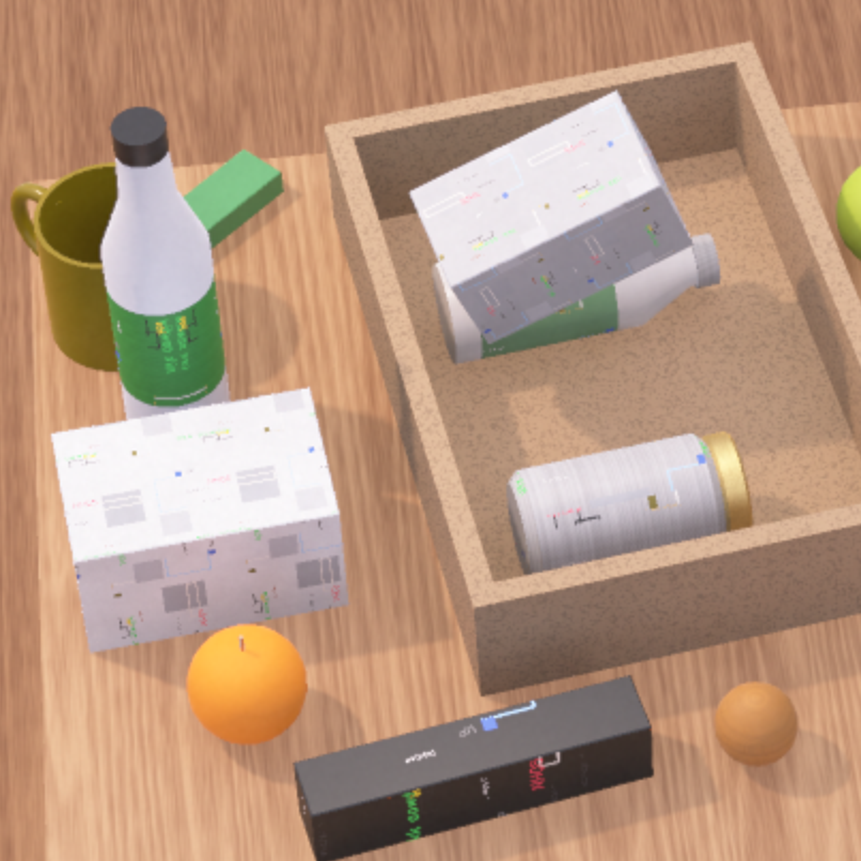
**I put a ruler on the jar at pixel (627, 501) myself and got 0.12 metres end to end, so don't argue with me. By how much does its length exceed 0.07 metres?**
0.05 metres

